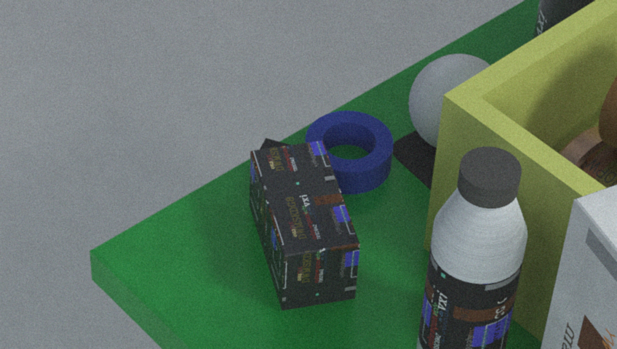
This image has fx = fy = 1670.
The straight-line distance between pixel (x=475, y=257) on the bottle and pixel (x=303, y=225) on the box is 123 millimeters.
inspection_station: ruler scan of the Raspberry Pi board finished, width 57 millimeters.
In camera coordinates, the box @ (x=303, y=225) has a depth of 909 millimeters.
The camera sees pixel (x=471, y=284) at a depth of 834 millimeters.
